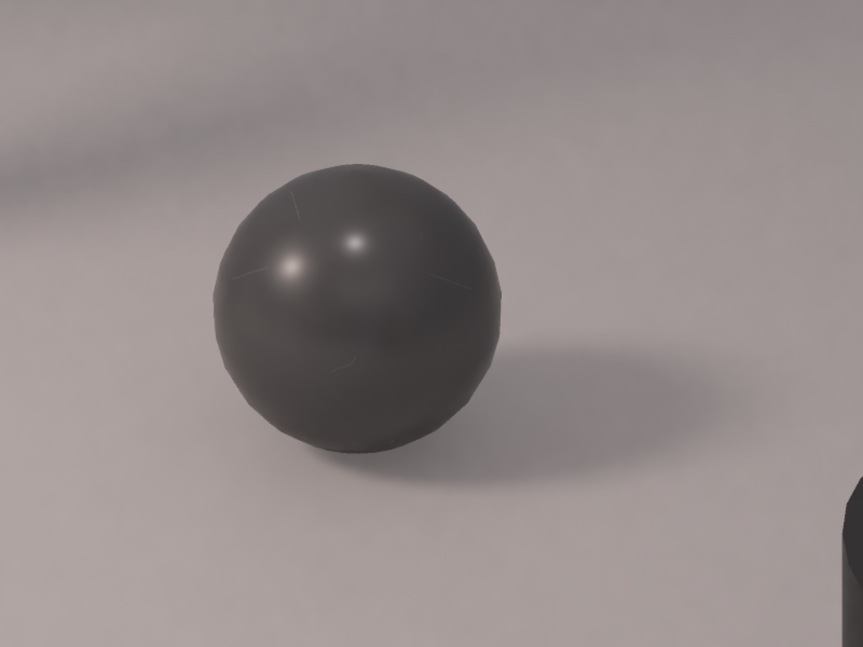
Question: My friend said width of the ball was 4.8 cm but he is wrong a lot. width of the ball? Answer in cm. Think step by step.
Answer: Distance from the camera ≈ 41.5 cm
Opposite edges: (228, 372), (484, 244)
Apparent size = √((484 - 228)² + (372 - 244)²) = 286 px
Focal length ≈ 1840 px
True size = distance from the camera × apparent size / focal length = 41.5 × 286 / 1840 = 6.5 cm
